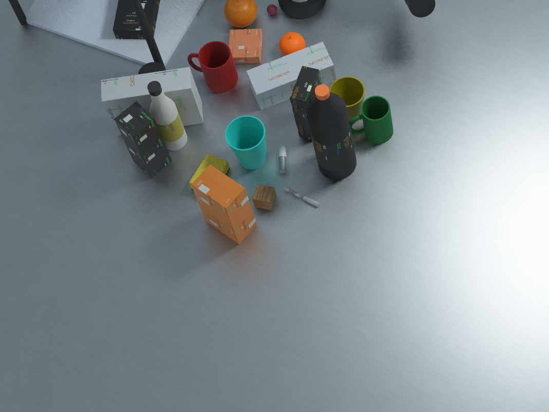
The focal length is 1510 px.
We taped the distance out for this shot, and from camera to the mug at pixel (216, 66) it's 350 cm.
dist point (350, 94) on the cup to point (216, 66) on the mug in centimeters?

34

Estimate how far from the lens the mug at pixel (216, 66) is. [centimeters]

350

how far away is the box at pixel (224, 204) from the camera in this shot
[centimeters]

314

